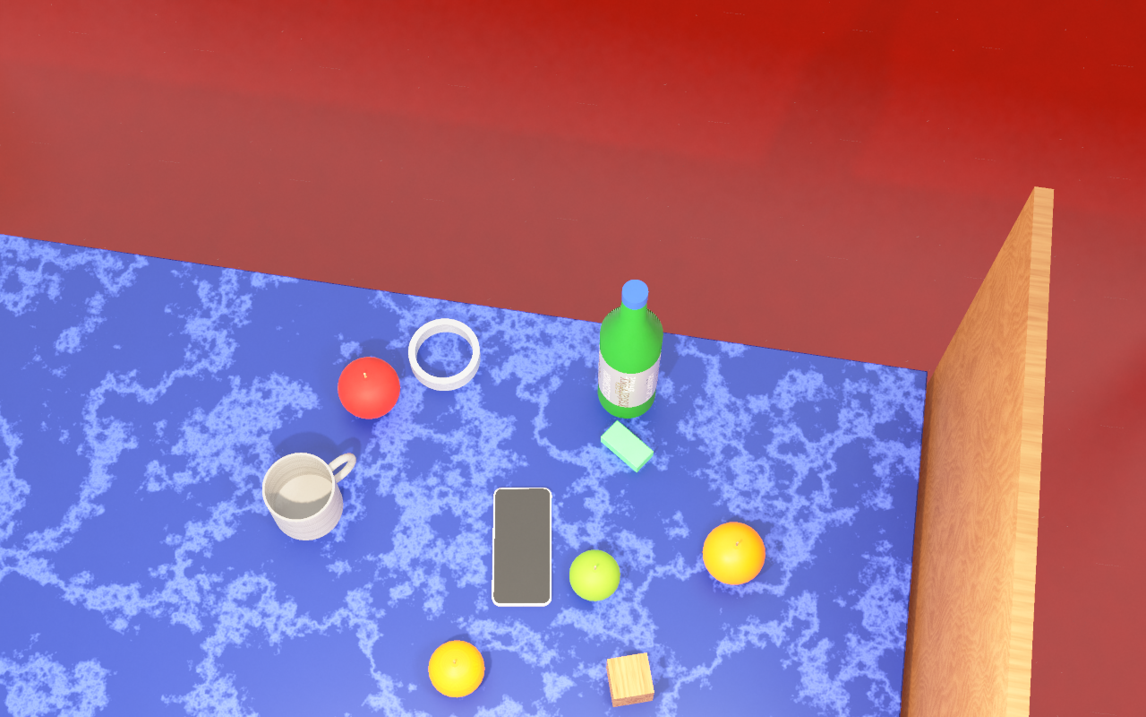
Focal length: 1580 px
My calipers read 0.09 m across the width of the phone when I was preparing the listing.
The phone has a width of 0.09 m.
